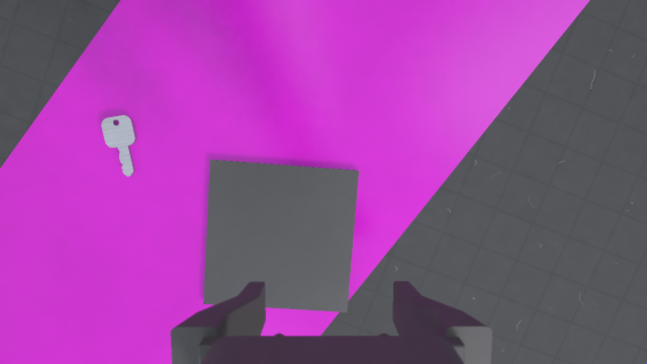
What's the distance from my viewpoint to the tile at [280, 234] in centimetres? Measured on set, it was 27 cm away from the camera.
27 cm

